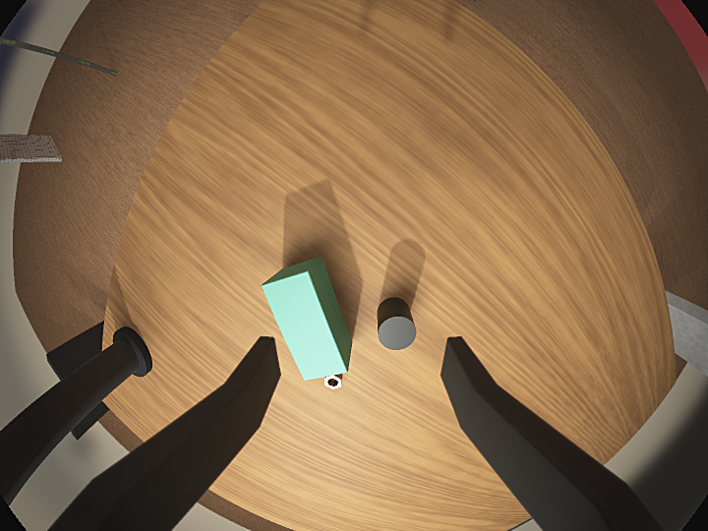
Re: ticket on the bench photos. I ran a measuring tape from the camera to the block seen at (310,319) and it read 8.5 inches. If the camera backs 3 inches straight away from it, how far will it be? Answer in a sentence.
That would be 11.5 inches.
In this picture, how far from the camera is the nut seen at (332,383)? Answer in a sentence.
That's 11.6 inches.
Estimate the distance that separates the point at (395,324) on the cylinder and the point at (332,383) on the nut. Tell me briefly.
Straight line: 5.2 inches.
